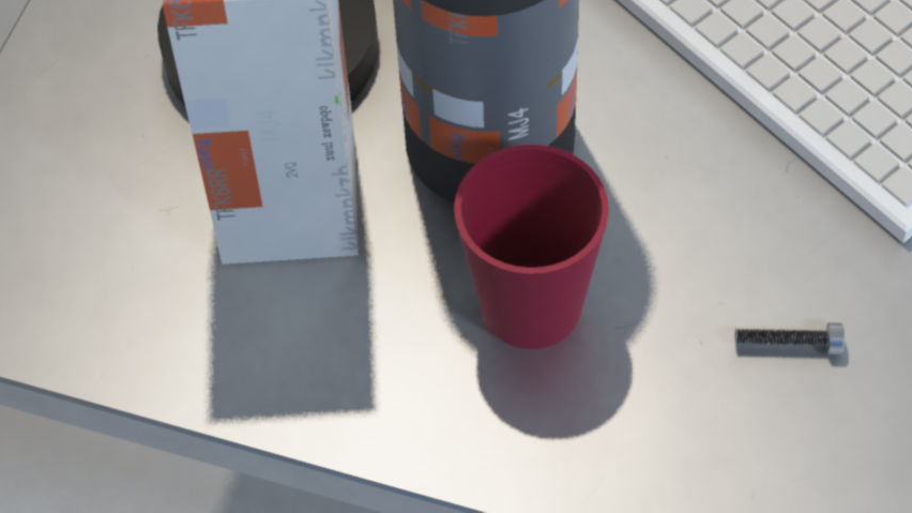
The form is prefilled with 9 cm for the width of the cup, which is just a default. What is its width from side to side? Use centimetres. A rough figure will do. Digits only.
6
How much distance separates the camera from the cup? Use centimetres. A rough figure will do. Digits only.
99
